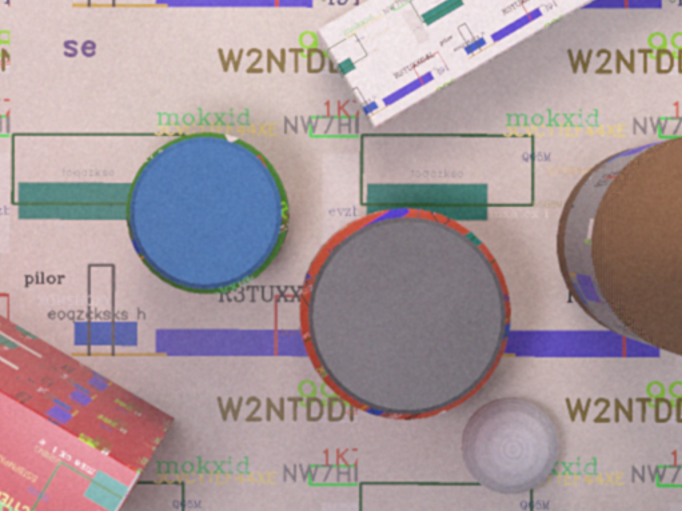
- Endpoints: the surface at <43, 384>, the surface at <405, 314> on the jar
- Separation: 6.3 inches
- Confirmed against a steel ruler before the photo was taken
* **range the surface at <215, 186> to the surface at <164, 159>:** 0.9 inches
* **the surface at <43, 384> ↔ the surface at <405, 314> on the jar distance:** 6.3 inches
